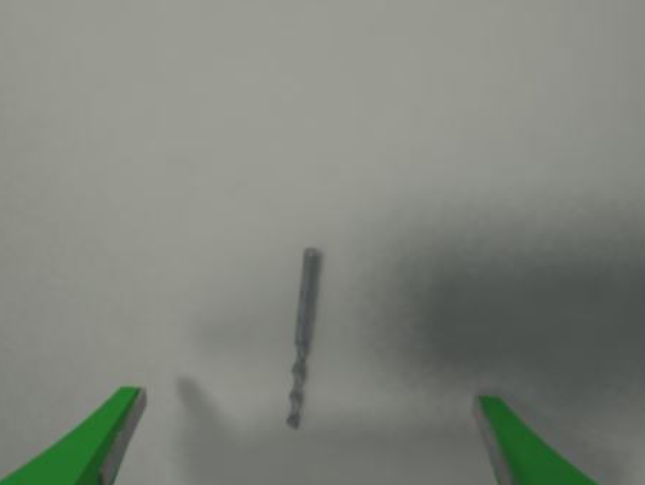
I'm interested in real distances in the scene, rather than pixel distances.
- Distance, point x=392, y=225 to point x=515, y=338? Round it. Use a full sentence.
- Taking depth into account, point x=392, y=225 and point x=515, y=338 are 4 cm apart.
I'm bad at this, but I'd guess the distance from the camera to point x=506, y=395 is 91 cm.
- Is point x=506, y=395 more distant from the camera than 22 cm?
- no
